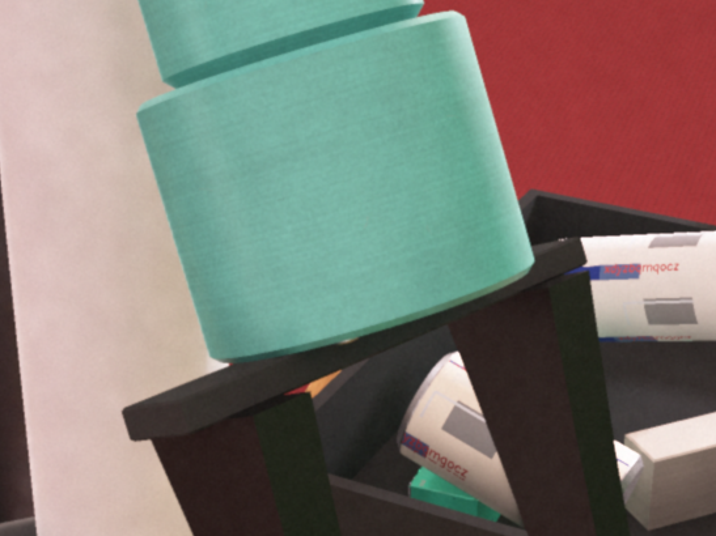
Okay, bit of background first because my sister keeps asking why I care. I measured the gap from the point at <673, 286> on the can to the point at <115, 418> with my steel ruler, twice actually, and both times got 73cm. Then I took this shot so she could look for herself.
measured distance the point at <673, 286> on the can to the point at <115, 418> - 73cm.
